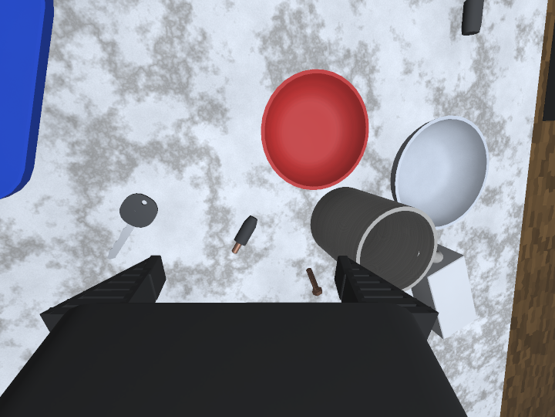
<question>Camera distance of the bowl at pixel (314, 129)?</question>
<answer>~25.2 centimetres</answer>
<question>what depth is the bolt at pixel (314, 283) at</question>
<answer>~28.6 centimetres</answer>
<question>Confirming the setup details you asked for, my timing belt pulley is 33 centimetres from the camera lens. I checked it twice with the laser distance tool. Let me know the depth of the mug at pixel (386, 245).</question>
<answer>~26.4 centimetres</answer>
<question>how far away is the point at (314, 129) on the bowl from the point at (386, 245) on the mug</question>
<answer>~12.6 centimetres</answer>
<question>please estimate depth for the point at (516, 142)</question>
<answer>~32.4 centimetres</answer>
